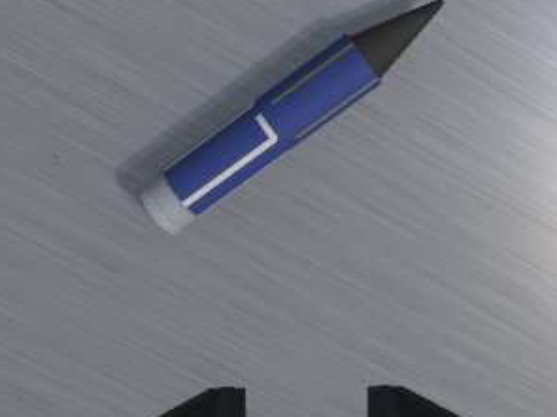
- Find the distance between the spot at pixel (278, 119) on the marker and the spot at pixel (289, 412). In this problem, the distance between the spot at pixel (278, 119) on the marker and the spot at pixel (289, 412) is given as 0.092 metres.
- 0.092 metres
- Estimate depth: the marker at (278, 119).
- about 0.262 metres
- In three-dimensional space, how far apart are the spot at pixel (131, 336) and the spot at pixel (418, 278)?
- about 0.084 metres
